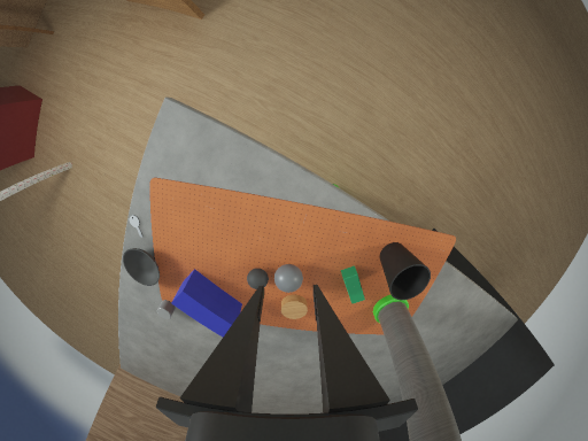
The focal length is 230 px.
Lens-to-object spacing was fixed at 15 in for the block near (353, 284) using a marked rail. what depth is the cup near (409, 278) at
13.9 in.
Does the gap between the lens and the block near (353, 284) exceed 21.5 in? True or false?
False.
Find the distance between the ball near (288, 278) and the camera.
13.9 in.
